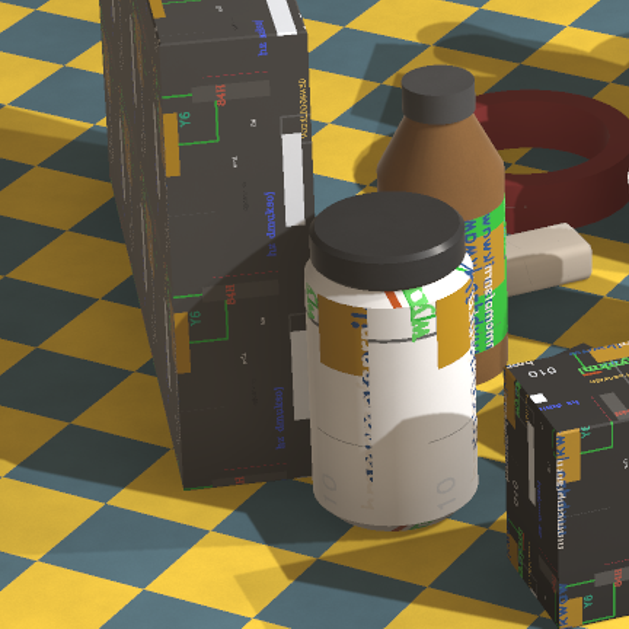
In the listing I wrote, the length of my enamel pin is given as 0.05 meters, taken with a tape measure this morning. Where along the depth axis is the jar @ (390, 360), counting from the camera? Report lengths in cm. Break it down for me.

True size ≈ 13.3 cm
Edges: (386, 191), (396, 530)
Apparent size = √((396 - 386)² + (530 - 191)²) = 339 px
Focal length ≈ 4610 px
Distance = focal length × true size / apparent size = 4610 × 13.3 / 339 = 180.9 cm
